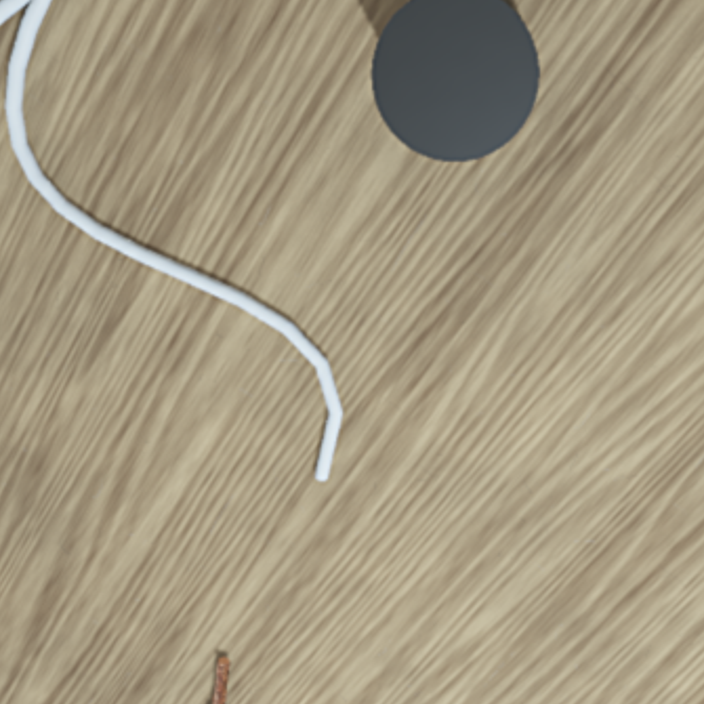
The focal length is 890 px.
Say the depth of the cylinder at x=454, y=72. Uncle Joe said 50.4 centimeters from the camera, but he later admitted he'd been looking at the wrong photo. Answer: roughly 24.7 centimeters
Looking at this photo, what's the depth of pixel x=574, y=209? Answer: roughly 32.7 centimeters
